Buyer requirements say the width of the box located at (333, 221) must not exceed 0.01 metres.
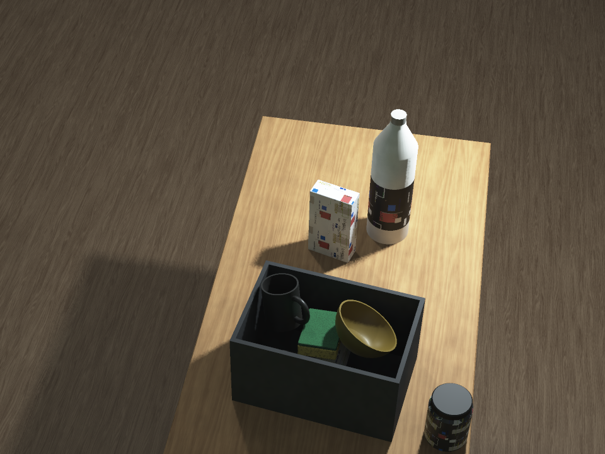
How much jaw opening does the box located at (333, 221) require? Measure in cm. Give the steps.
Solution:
Distance ≈ 229.5 cm
Opposite edges: (309, 219), (357, 223)
Size in the image = √((357 - 309)² + (223 - 219)²) = 48 px
Focal length ≈ 1150 px
True size = distance · size in the image / focal length = 229.5 · 48 / 1150 = 9.6 cm
